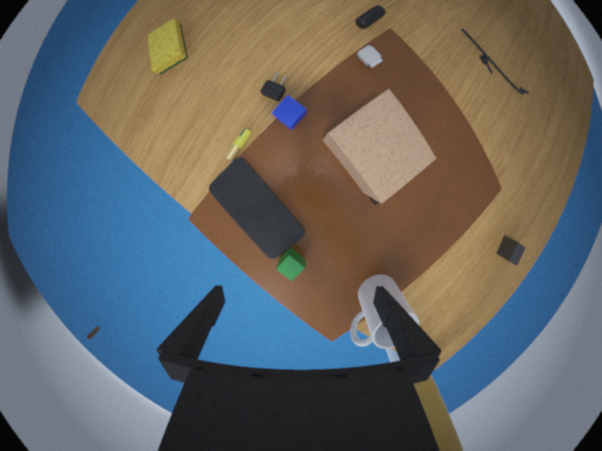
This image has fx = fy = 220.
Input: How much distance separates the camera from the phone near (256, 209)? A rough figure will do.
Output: 31 cm
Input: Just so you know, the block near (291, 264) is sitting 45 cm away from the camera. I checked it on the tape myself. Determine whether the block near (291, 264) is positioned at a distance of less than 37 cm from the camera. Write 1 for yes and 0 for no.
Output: 0
